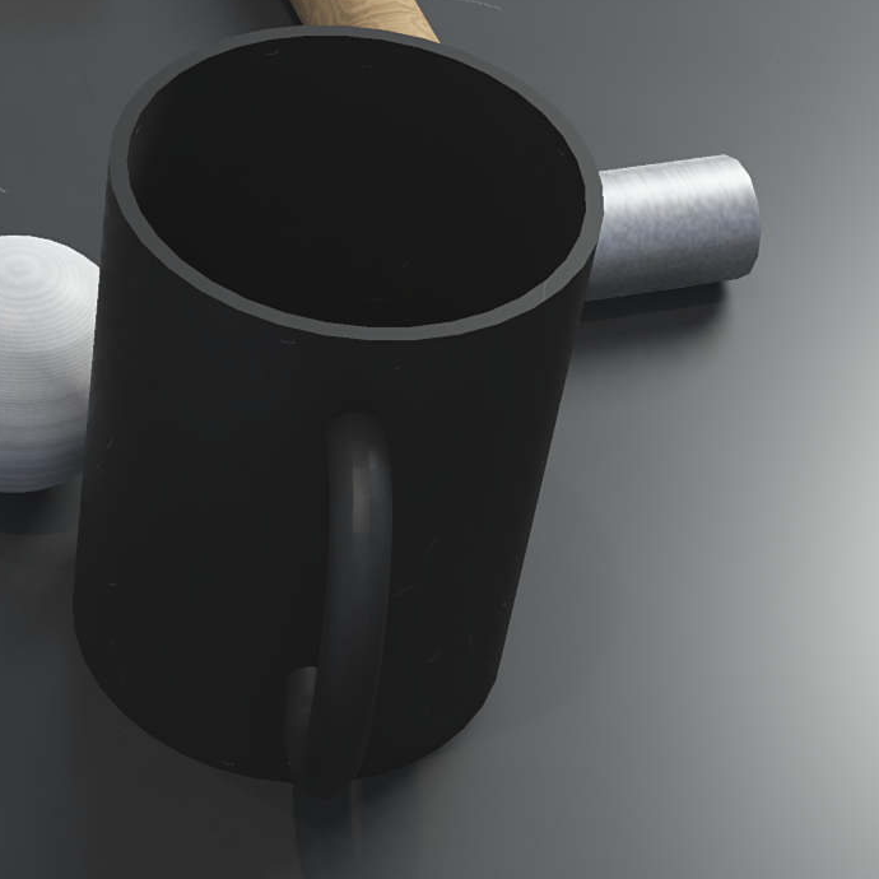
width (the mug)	7.9 centimeters
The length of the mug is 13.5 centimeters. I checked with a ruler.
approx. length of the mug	13.5 centimeters
